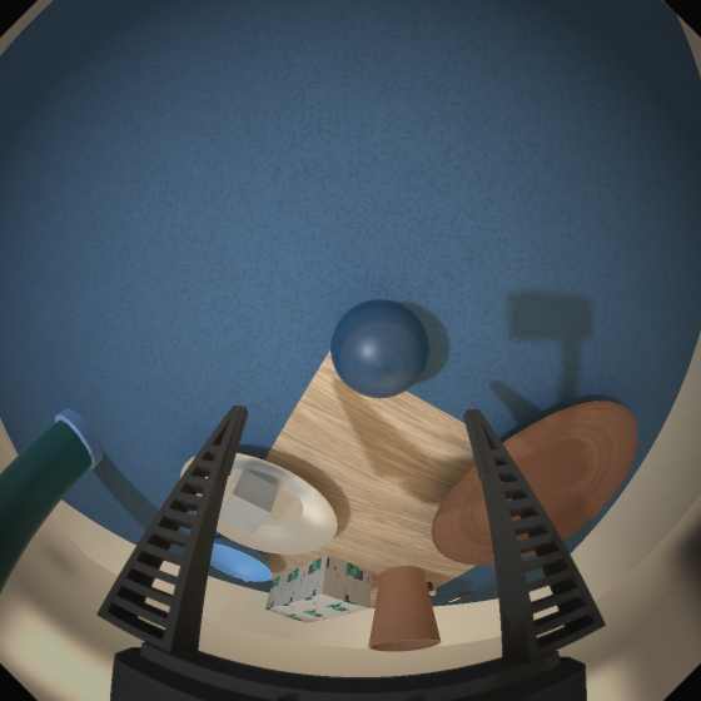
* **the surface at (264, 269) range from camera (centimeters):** 18
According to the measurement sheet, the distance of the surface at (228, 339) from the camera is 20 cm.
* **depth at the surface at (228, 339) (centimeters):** 20
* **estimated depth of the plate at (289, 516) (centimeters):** 26
